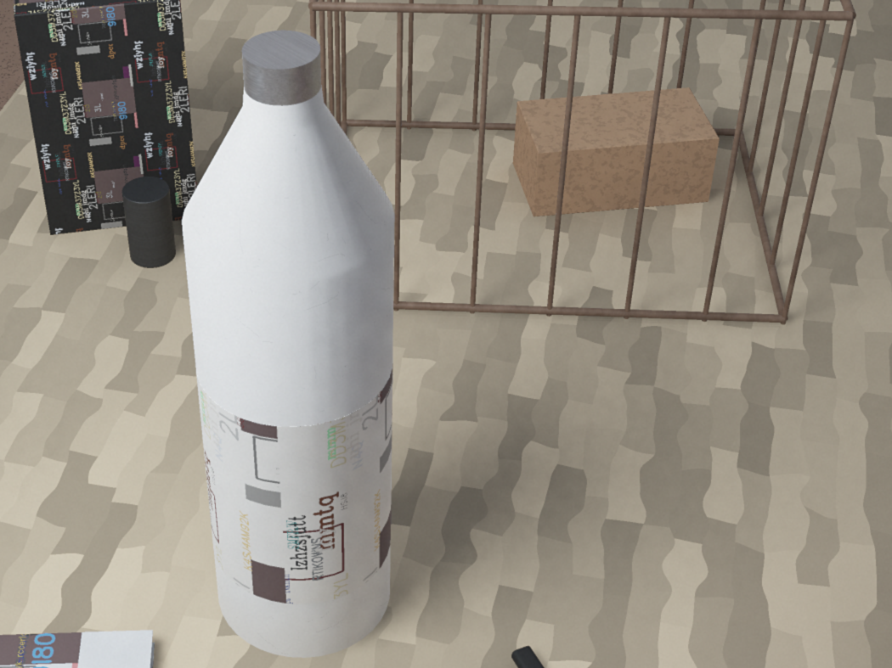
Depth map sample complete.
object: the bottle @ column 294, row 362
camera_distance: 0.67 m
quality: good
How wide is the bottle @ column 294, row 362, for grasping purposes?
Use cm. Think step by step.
Distance from the camera = 67.0 cm (from the question)
Endpoints: (194, 344), (392, 344)
Size in pixels = 392 - 194 = 198 px
Focal length ~ 1530 px
Real size = distance from the camera * size in pixels / focal length = 67.0 * 198 / 1530 = 8.7 cm
